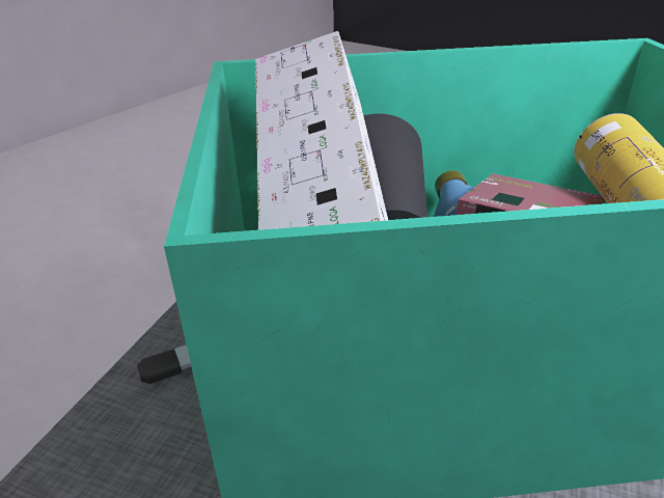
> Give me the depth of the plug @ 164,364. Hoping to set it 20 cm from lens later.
about 47.6 cm
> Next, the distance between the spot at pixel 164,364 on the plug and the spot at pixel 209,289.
about 24.4 cm
